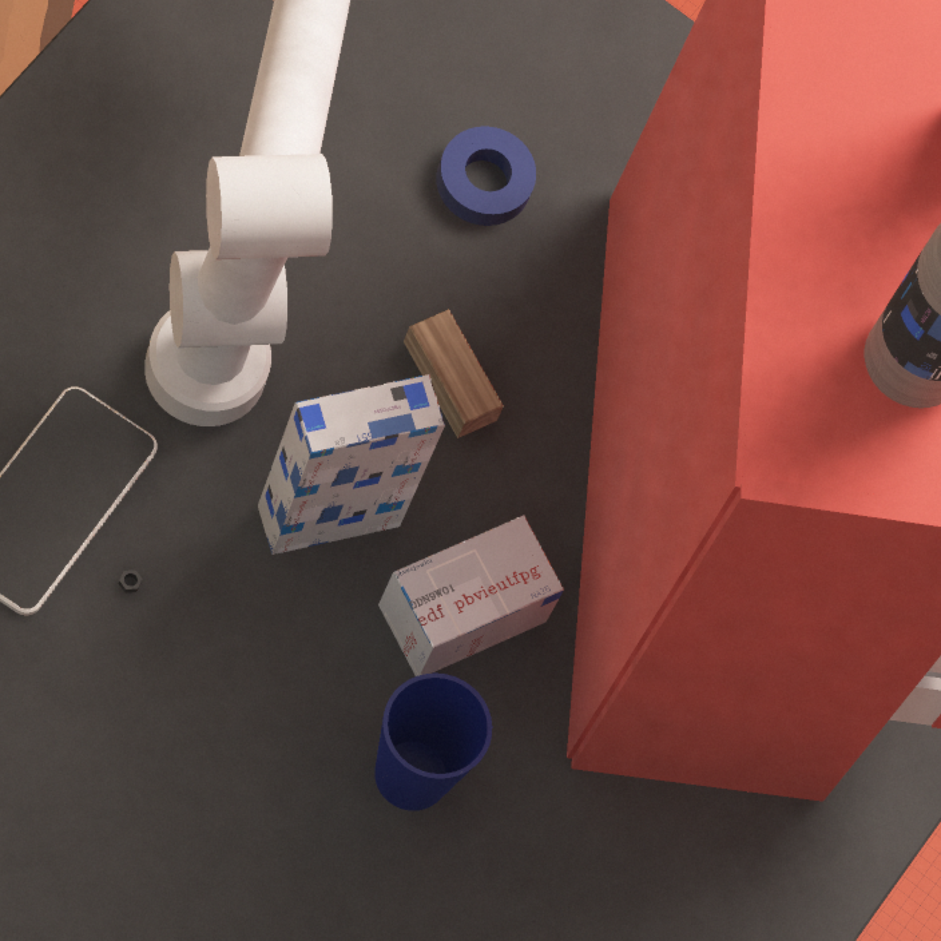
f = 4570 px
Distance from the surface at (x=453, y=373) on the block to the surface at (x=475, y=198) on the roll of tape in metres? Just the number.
0.13
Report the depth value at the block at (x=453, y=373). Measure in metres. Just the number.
3.01
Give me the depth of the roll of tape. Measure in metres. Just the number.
3.08
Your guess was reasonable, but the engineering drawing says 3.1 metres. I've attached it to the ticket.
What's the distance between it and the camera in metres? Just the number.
3.1
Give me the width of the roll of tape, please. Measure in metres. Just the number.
0.06
